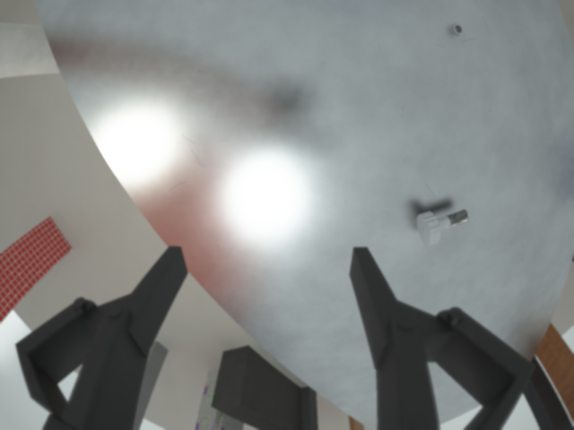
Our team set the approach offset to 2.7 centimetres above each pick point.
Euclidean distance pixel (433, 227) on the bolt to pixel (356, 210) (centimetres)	6.7
